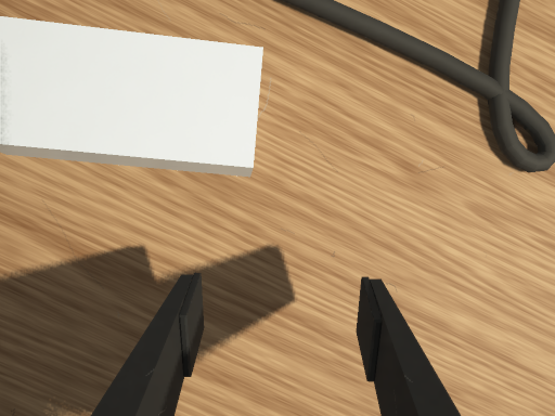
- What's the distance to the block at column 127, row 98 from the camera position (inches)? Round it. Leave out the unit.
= 5
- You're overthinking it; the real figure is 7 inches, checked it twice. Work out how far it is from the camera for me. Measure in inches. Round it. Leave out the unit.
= 7
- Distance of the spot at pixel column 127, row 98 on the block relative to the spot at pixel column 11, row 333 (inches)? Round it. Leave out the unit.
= 4
